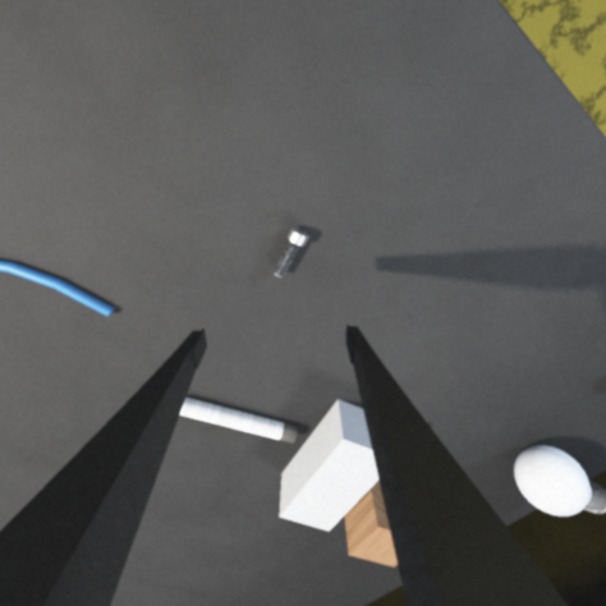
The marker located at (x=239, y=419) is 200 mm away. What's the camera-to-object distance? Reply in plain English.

You said it's 200 mm.

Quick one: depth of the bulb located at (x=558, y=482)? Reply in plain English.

194 mm from the camera.

